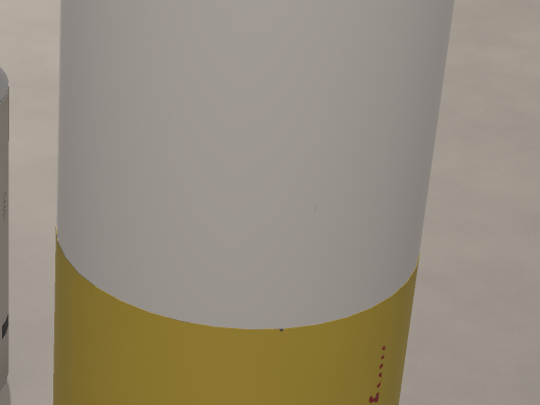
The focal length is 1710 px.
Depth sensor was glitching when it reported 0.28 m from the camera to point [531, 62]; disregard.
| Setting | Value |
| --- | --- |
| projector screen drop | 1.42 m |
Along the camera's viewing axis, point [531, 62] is 0.91 m out.
